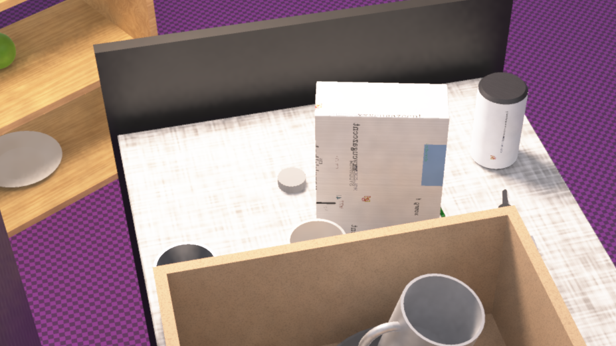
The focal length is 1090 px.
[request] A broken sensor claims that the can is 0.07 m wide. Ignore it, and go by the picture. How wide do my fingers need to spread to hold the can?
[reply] 0.06 m.
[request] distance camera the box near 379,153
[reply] 1.27 m.
